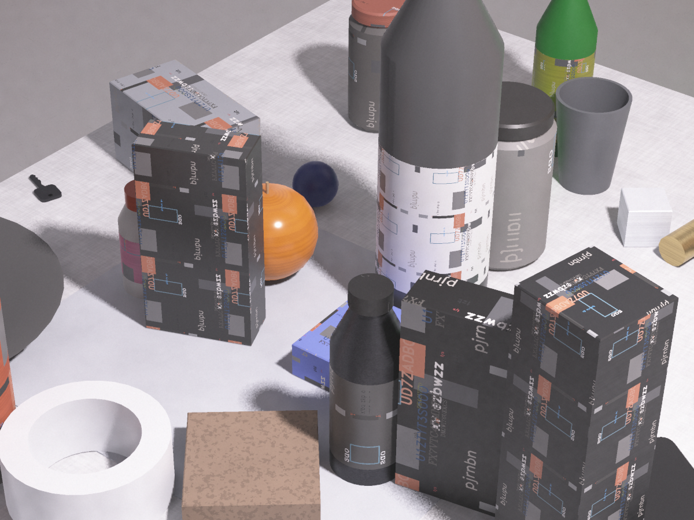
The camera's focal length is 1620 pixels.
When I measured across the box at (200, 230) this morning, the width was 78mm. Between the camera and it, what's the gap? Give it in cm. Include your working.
Real size = 7.8 cm (given)
Opposite edges: (139, 234), (263, 230)
Size in pixels = √((263 − 139)² + (234 − 230)²) = 124 px
Depth = focal length × real size / size in pixels = 1620 × 7.8 / 124 = 101.9 cm
